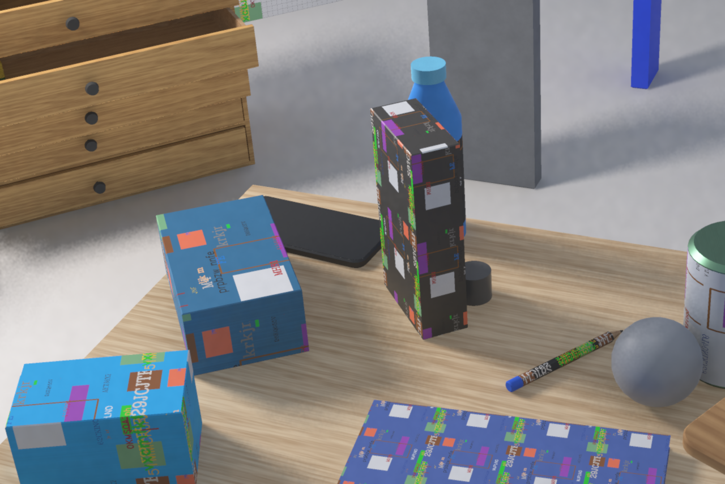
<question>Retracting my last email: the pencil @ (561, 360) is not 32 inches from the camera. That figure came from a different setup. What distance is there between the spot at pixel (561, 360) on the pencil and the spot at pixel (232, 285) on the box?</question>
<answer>Around 10.5 inches.</answer>
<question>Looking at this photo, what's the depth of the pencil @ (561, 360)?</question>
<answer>Around 41.9 inches.</answer>
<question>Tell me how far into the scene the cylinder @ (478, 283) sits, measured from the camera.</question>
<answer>Around 44.8 inches.</answer>
